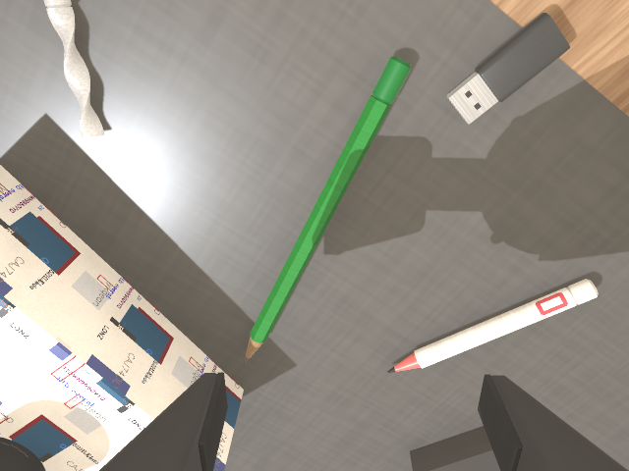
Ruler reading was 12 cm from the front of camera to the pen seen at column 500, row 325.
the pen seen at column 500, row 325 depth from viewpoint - 12 cm.
